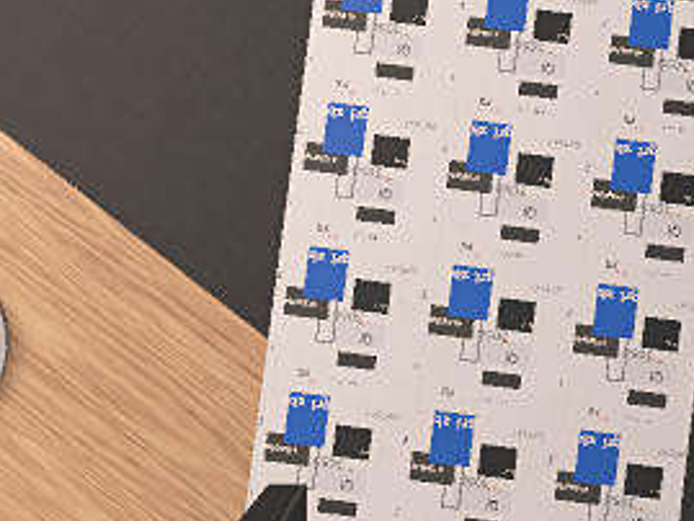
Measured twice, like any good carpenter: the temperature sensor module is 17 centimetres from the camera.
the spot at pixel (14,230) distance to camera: 45.7 centimetres
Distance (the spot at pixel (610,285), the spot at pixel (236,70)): 21.3 centimetres
